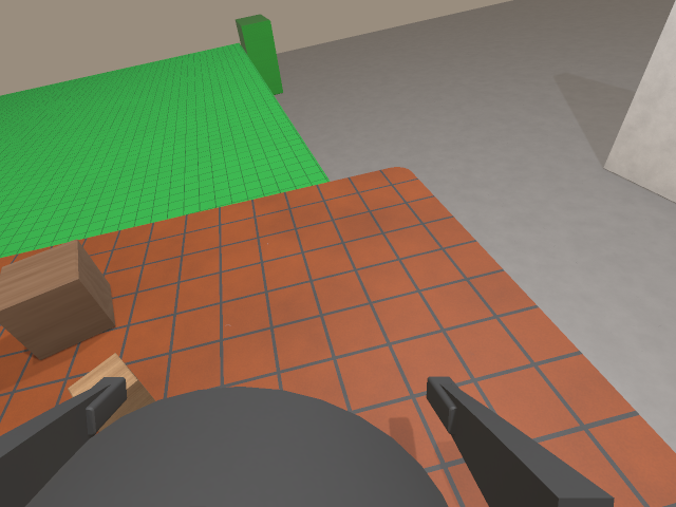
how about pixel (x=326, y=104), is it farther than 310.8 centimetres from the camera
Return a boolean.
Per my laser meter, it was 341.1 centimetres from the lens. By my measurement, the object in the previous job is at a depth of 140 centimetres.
True
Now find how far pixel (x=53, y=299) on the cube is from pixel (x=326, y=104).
348.4 centimetres
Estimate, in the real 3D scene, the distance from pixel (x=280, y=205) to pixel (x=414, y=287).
18.8 centimetres
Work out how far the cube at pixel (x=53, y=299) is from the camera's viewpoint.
24.7 centimetres
